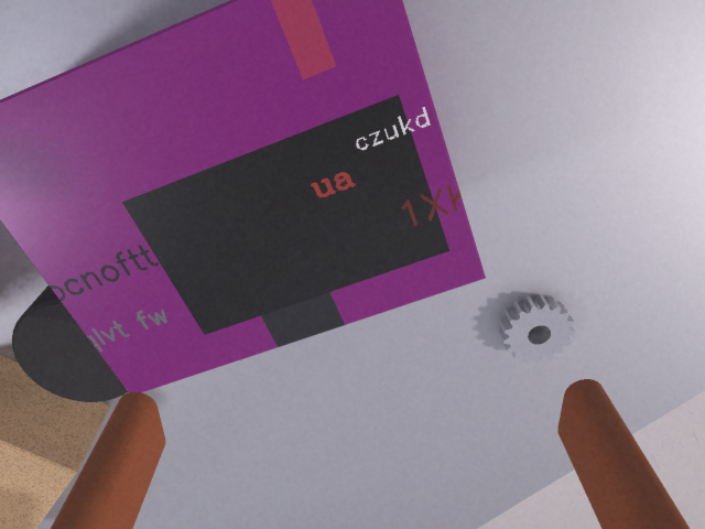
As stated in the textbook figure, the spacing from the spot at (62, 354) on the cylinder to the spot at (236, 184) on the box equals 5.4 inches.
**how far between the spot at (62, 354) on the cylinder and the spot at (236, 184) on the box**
It comes to 5.4 inches.

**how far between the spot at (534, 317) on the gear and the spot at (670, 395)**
4.3 inches

